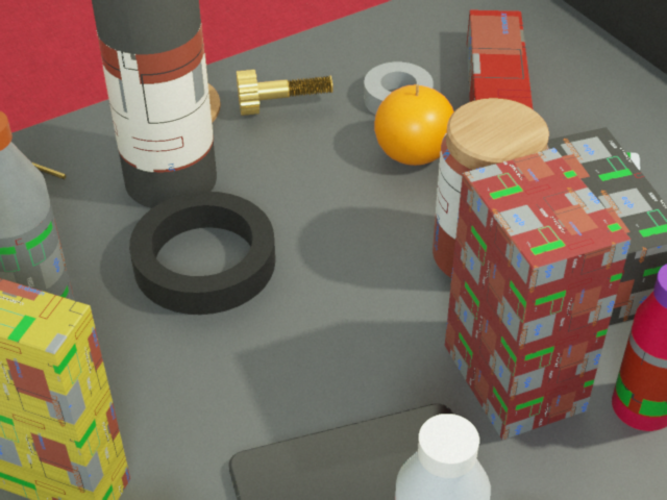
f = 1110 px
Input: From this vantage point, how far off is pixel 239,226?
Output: Roughly 86.6 cm.
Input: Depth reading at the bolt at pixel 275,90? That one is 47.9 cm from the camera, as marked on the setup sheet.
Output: 47.9 cm.
